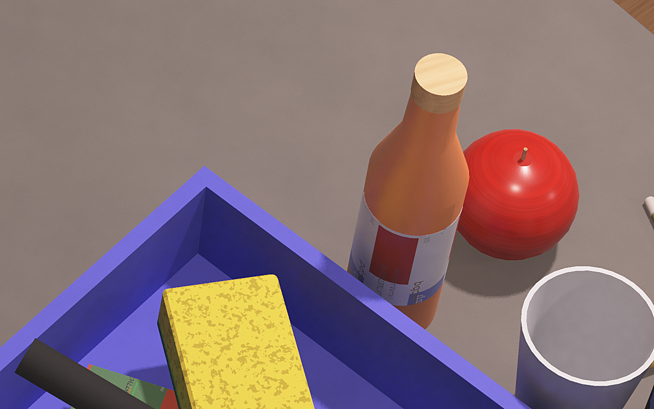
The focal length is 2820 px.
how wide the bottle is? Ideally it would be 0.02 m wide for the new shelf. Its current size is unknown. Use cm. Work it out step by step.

Depth ≈ 165.6 cm
Edges: (366, 174), (464, 198)
Apparent size = √((464 − 366)² + (198 − 174)²) = 101 px
Actual size = depth × apparent size / focal length = 165.6 × 101 / 2820 = 5.9 cm
